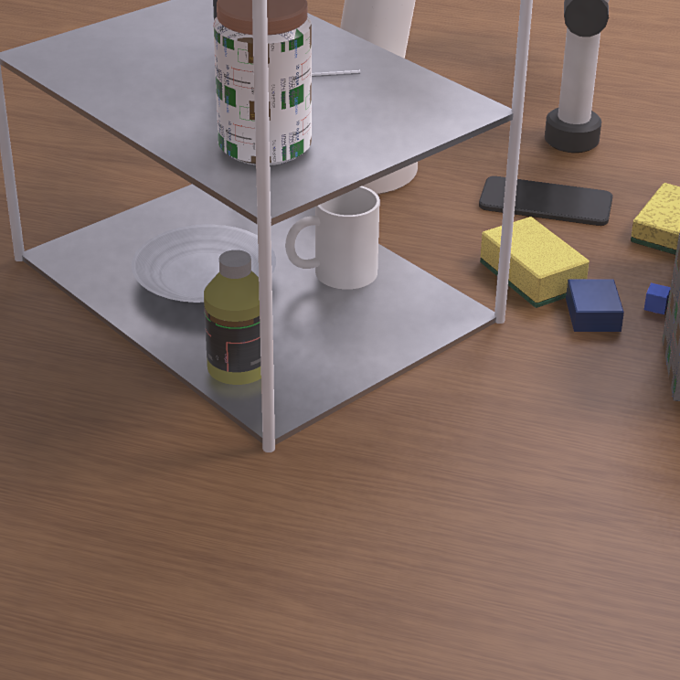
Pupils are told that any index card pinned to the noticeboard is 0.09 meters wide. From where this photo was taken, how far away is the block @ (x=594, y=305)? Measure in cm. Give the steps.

Real span ≈ 5.6 cm
Edge pixels: (568, 305), (621, 305)
Apparent span = 621 − 568 = 53 px
Focal length ≈ 1450 px
Distance from the camera = focal length × real span ÷ apparent span = 1450 × 5.6 ÷ 53 = 153.2 cm
